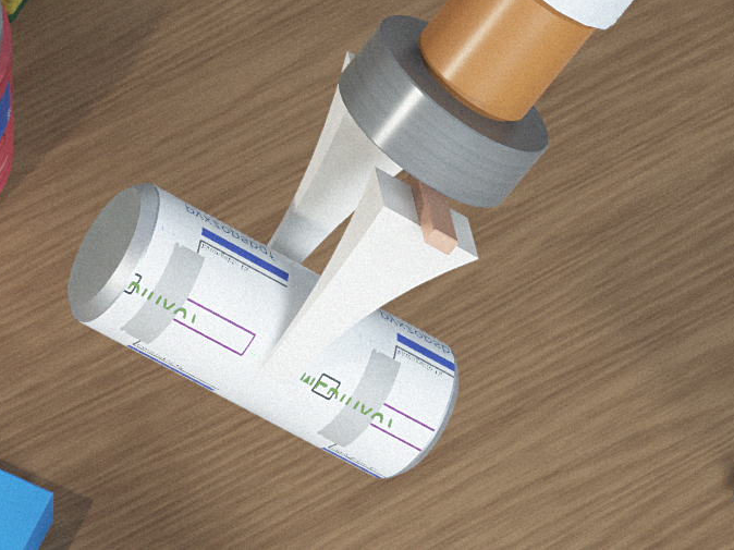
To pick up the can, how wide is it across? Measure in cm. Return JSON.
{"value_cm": 5.2}

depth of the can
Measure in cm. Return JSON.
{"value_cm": 115}

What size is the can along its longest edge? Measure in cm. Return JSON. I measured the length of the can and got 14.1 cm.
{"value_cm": 14.1}

